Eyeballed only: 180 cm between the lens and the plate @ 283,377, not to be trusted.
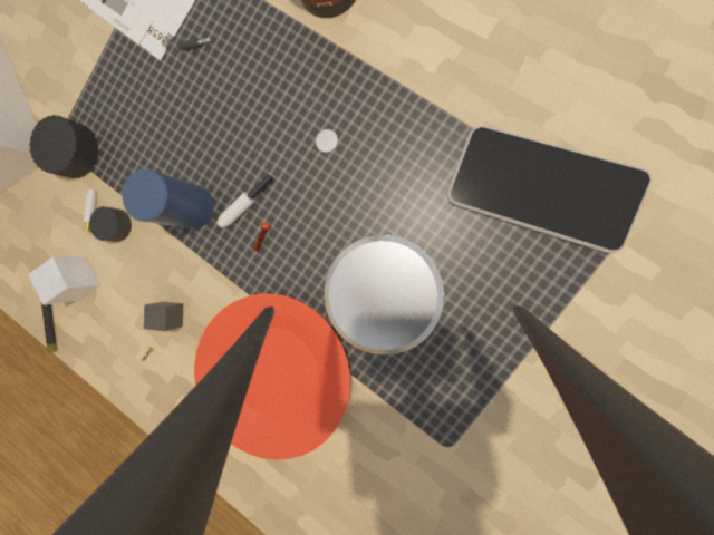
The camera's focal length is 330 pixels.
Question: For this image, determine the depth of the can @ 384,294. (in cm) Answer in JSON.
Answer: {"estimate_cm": 20.2}

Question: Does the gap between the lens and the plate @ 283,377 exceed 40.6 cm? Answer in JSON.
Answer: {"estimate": false}

